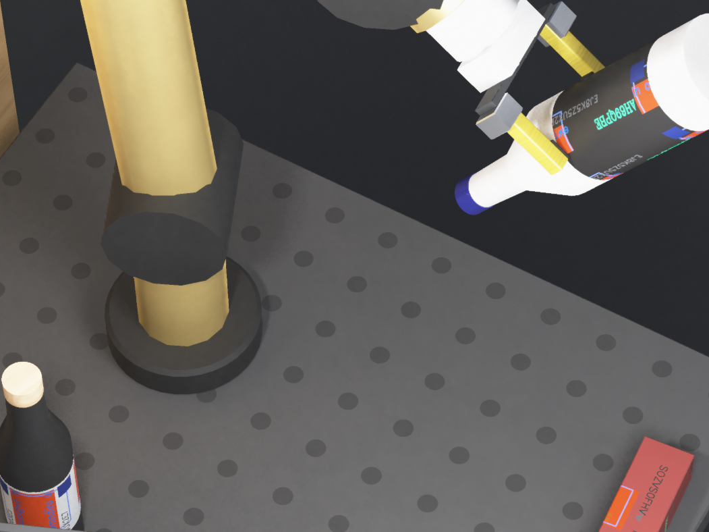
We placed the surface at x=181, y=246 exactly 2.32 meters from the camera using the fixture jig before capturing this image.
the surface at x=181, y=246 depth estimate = 2.32 meters.
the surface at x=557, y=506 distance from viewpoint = 2.41 meters.
